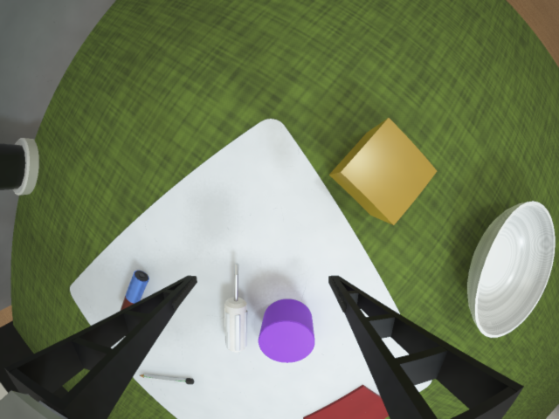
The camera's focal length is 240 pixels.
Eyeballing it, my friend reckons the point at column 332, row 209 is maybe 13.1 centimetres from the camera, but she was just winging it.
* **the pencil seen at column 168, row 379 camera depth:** 23.5 centimetres
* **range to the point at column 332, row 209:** 20.7 centimetres
